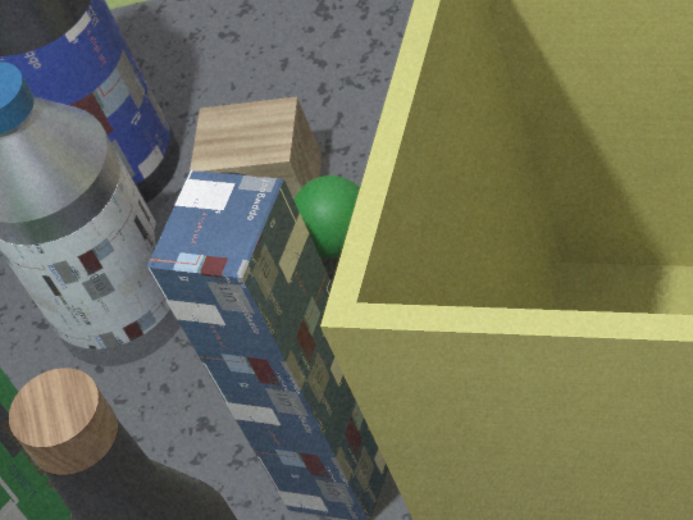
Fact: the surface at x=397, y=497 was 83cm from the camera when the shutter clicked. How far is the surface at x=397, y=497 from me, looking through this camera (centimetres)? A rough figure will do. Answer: 83cm
